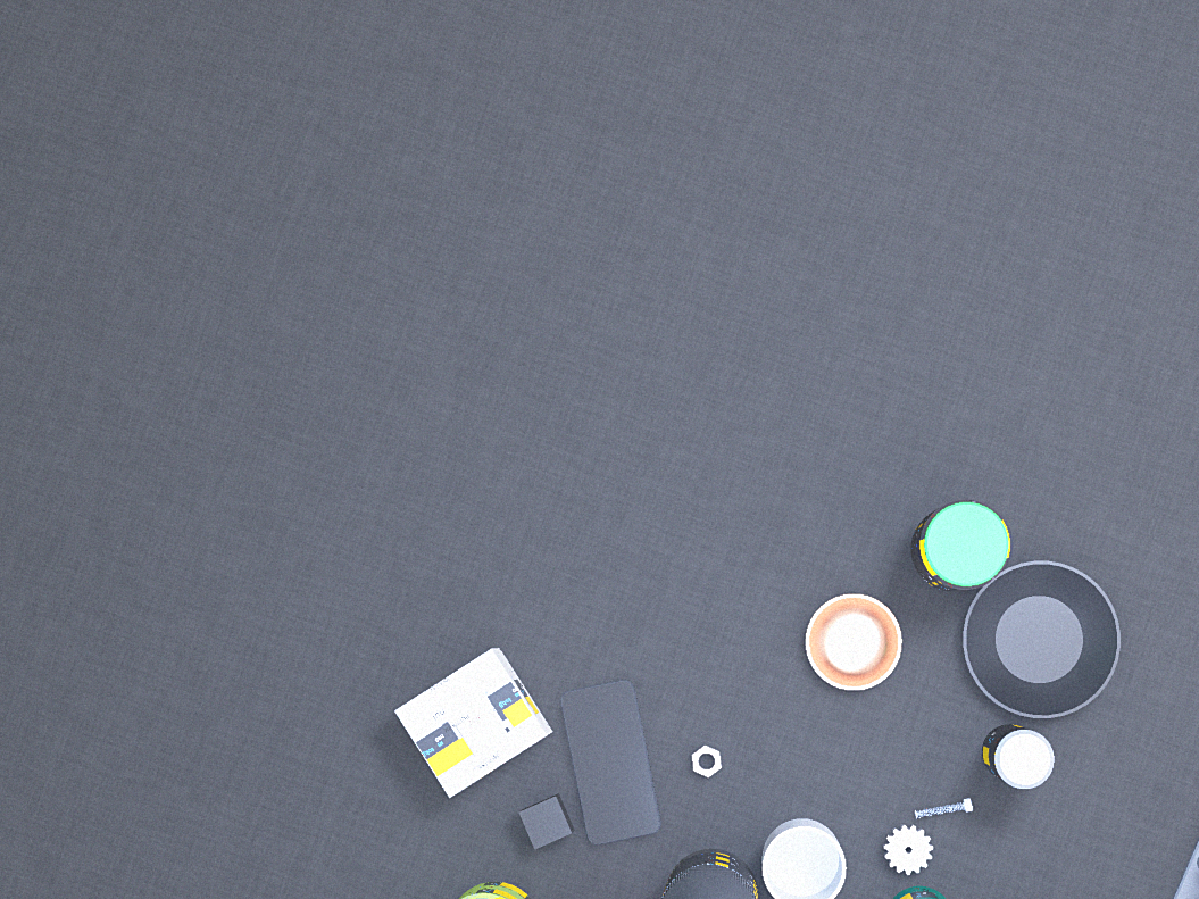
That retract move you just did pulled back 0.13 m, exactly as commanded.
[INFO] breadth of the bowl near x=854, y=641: 0.09 m
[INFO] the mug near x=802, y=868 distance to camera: 2.35 m
